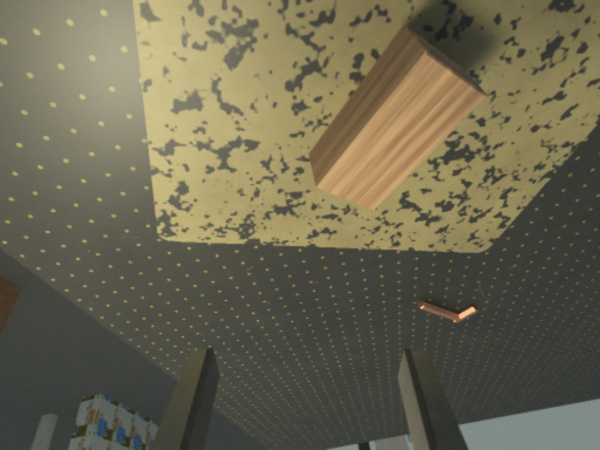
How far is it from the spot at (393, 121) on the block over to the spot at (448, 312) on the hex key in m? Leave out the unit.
0.286
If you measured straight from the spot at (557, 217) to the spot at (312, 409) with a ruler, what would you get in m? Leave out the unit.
0.473
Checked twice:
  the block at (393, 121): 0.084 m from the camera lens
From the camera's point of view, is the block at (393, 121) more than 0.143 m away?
no
